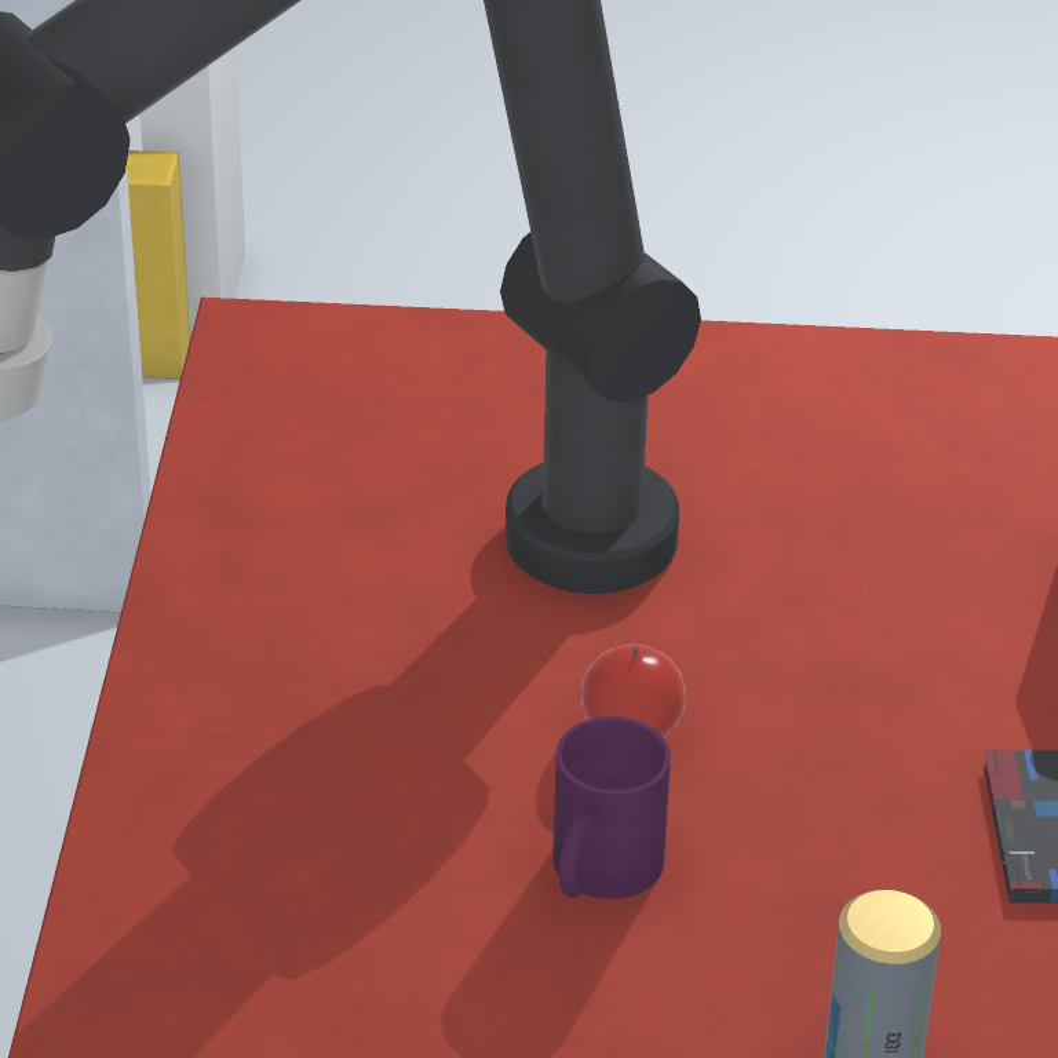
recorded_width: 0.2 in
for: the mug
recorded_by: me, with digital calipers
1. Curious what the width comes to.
About 0.2 feet, going by the photo. Is 0.2 in a typo?
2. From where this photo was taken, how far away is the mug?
Roughly 6 feet.
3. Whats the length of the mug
That's around 0.3 feet.
